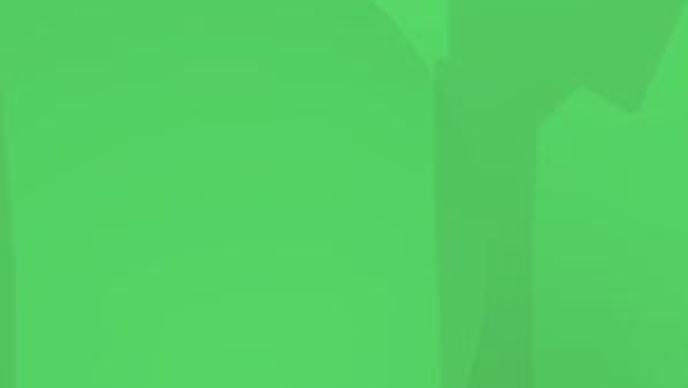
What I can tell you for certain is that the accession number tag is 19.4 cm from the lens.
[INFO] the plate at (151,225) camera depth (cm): 14.8
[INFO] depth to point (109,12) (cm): 15
